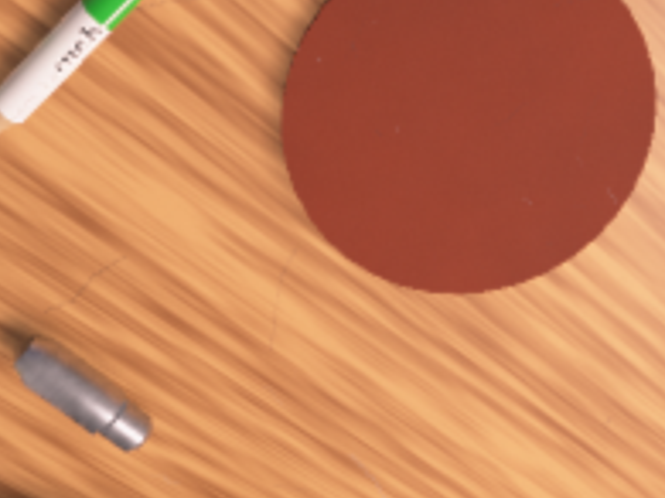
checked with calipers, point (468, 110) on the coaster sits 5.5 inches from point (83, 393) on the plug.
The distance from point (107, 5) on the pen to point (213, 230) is 2.7 inches.
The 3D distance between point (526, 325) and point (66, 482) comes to 6.4 inches.
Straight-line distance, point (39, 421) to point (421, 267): 5.3 inches.
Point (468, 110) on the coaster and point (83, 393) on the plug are 5.5 inches apart.
